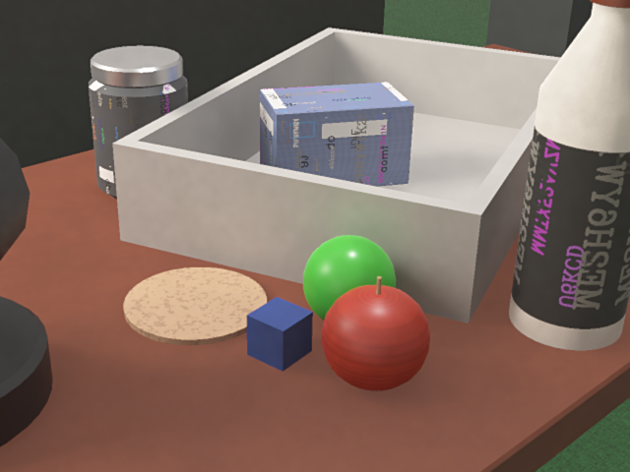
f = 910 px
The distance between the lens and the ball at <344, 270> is 529mm.
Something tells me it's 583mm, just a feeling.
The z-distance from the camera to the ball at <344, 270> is 529mm.
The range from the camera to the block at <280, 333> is 509mm.
